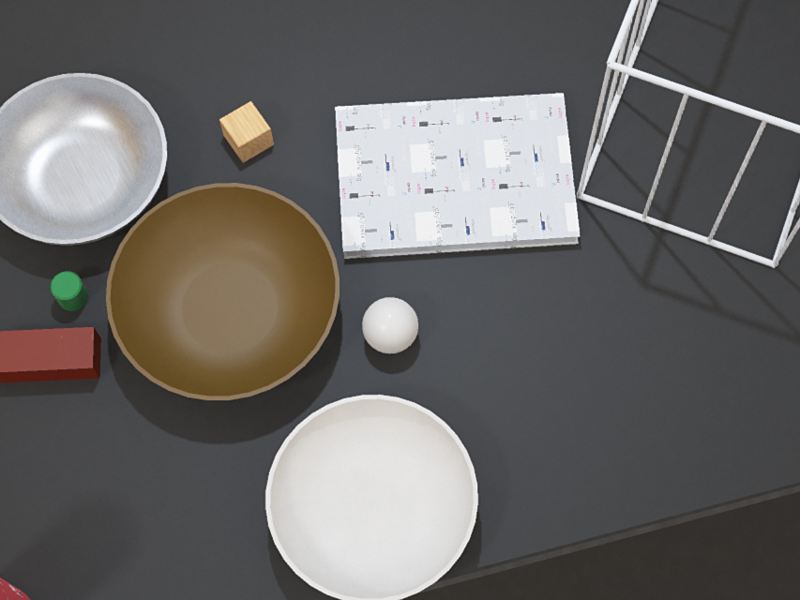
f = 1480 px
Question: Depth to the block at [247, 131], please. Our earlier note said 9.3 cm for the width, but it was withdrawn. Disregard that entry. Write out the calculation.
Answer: True size: about 3.1 cm
Opposite edges: (229, 142), (264, 121)
Apparent size = sqrt((264 - 229)^2 + (142 - 121)^2) = 41 px
Distance from the camera = focal length * true size / apparent size = 1480 * 3.1 / 41 = 111.9 cm
